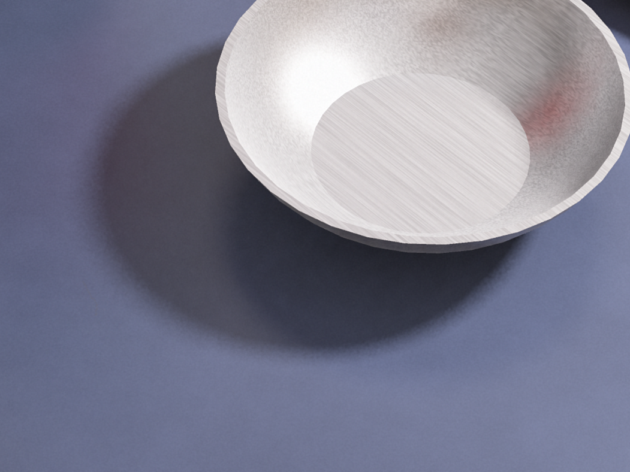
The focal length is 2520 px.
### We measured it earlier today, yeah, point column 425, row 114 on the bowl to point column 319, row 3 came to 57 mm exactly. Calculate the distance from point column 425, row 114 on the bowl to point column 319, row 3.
57 mm

